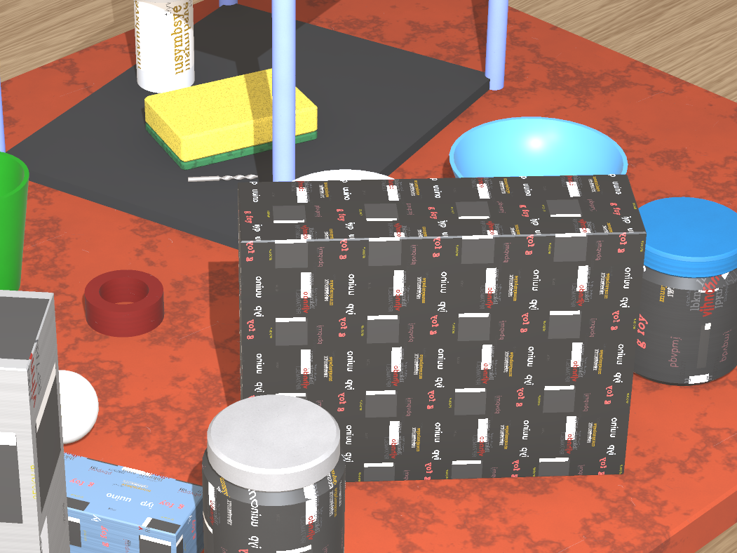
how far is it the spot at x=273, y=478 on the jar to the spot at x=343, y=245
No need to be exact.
~15 cm
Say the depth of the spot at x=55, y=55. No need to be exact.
Maybe 365 cm.
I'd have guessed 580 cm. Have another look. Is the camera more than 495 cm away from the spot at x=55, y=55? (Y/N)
N
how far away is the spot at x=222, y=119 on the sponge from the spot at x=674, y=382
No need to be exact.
approx 40 cm
